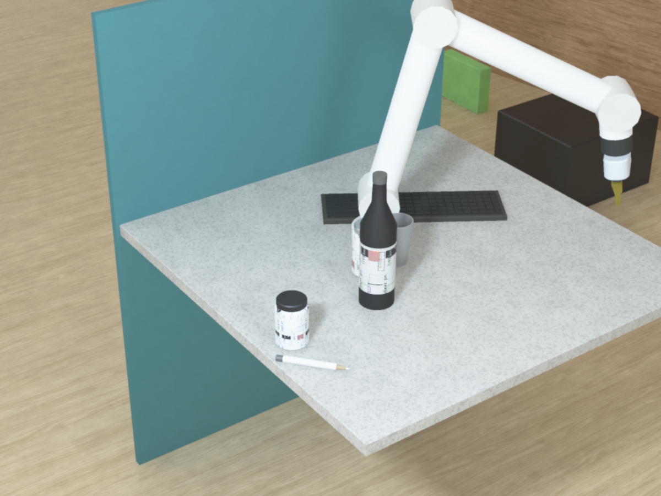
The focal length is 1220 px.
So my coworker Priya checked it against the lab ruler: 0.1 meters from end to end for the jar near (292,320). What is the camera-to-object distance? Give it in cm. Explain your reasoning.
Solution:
True size = 10.0 cm, as given
Opposite edges: (291, 290), (291, 350)
Apparent size = 350 − 290 = 60 px
Depth = focal length × true size ÷ apparent size = 1220 × 10.0 ÷ 60 = 203.3 cm
